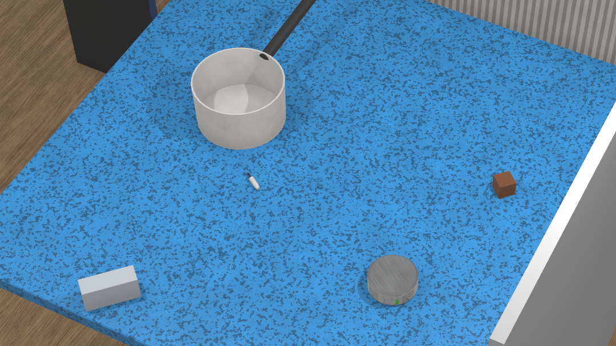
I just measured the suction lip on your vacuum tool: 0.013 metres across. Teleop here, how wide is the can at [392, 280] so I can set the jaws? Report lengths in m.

Approximately 0.08 metres.

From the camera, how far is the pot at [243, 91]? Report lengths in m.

It's roughly 2.51 metres from the lens.

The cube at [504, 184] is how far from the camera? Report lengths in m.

About 2.34 metres.

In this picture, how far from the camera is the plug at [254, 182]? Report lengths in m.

Estimated at 2.37 metres.

